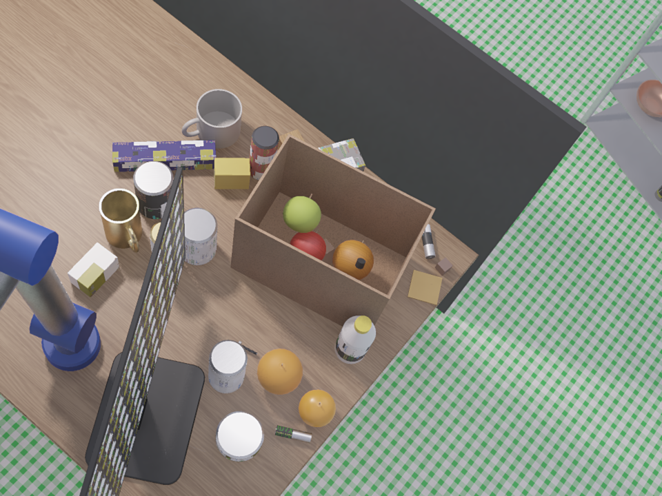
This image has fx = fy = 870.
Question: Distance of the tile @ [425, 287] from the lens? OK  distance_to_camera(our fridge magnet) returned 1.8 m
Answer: 1.73 m

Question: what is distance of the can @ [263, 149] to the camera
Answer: 1.67 m

